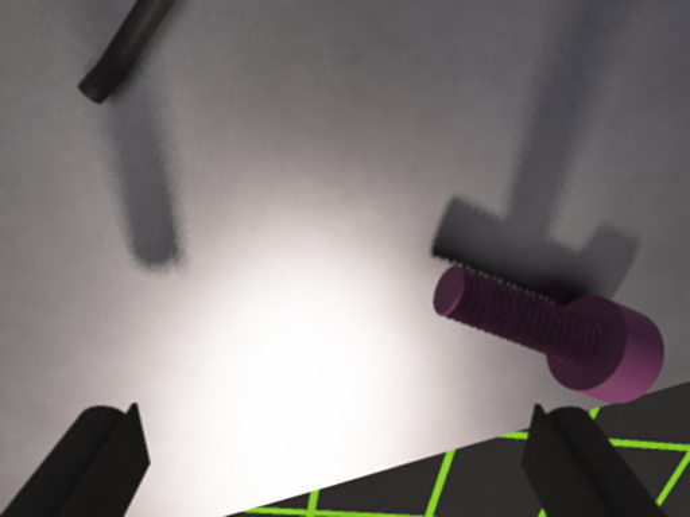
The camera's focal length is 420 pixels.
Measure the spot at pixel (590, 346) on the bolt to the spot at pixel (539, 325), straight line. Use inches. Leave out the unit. 0.7
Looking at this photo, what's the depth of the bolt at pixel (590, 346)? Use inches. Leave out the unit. 4.8
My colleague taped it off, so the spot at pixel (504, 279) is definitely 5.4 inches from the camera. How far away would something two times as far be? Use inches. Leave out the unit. 10.8
